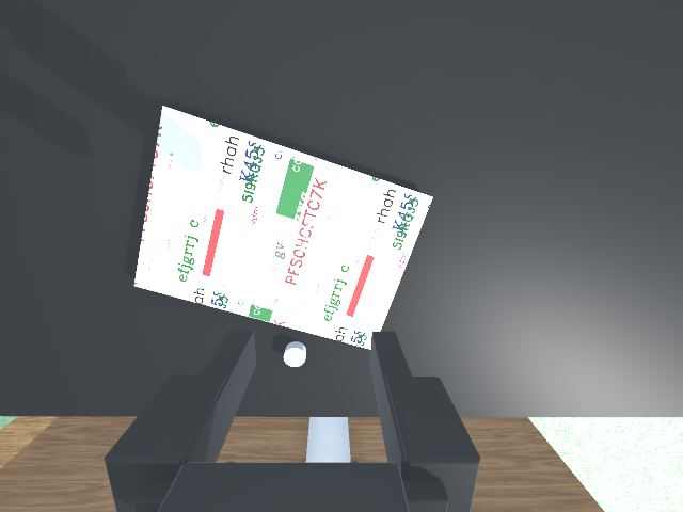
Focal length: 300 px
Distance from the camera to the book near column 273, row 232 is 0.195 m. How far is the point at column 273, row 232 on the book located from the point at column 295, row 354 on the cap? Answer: 0.092 m
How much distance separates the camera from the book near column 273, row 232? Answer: 0.195 m
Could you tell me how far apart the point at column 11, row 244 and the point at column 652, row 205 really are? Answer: 0.437 m
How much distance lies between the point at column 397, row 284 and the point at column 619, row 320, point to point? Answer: 0.18 m
